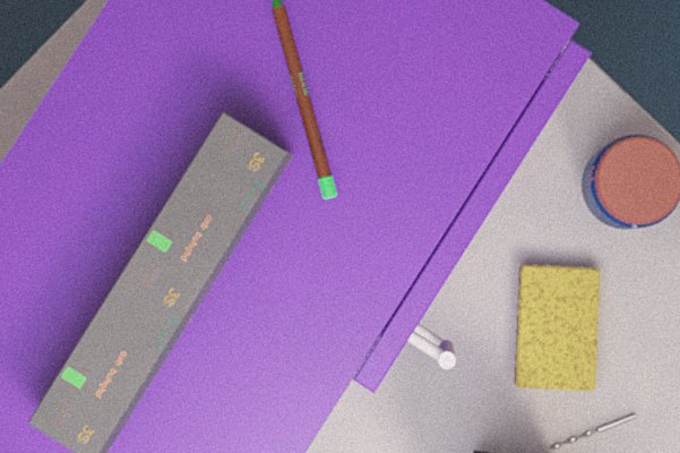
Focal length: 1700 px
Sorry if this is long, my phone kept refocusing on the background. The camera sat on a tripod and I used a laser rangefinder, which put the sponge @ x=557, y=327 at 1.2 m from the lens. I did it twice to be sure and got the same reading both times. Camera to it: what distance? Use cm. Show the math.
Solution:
Distance from the camera = 120.0 cm (your figure)
Answer: 120.0 cm
